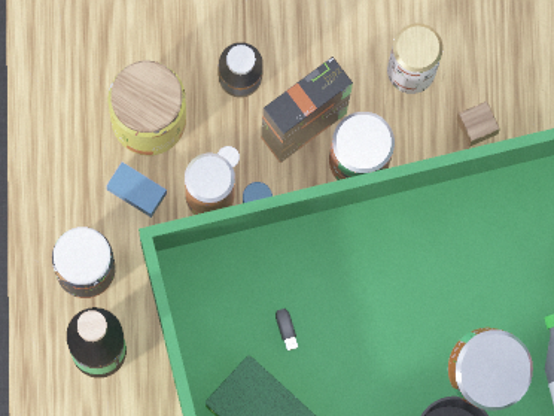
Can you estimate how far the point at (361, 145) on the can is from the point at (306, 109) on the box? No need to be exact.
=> 0.1 m
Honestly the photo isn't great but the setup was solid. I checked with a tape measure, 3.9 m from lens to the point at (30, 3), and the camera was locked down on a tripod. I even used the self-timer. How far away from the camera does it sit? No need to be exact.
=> 3.9 m
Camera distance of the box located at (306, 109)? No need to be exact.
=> 3.7 m
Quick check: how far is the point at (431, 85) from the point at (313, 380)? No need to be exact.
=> 0.3 m
